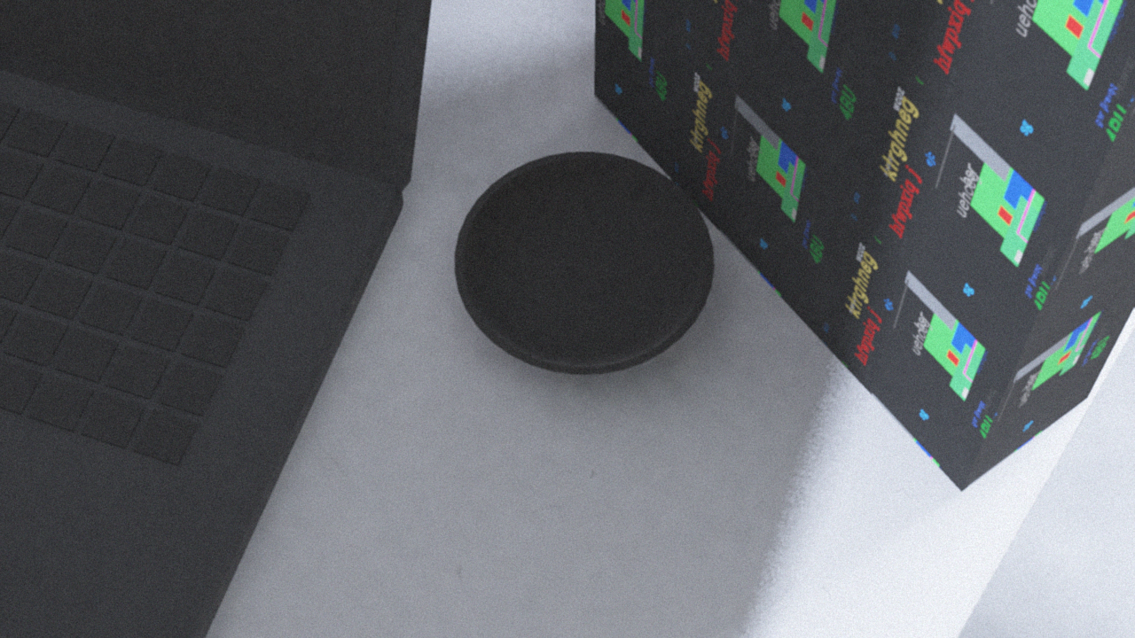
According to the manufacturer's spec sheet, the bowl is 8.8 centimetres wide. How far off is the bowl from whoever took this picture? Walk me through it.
True span = 8.8 cm, as given
Endpoints: (454, 263), (714, 263)
Span in pixels = 714 − 454 = 260 px
Focal length ≈ 1910 px
Depth = focal length × true span ÷ span in pixels = 1910 × 8.8 ÷ 260 = 64.6 cm
